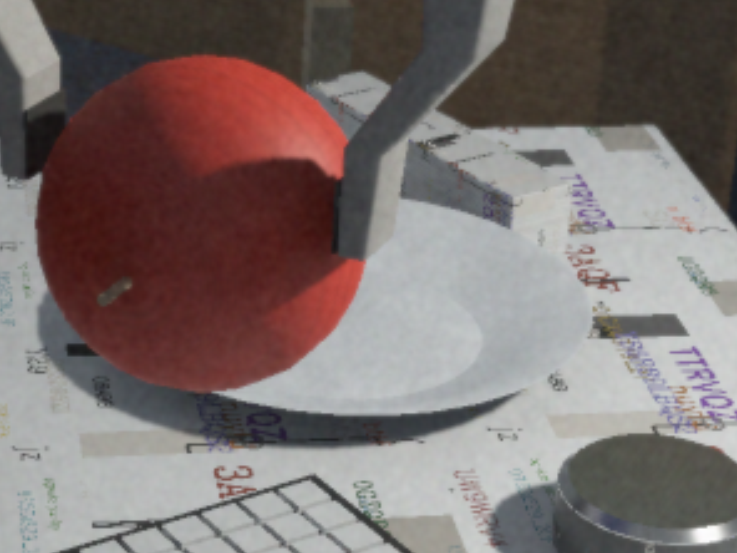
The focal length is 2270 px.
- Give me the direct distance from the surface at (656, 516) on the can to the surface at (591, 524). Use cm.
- 2.6 centimetres
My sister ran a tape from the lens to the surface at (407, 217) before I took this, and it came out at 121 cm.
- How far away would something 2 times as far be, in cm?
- 242 centimetres
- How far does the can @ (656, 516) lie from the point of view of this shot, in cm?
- 92.1 centimetres
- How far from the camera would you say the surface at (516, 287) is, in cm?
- 115.5 centimetres
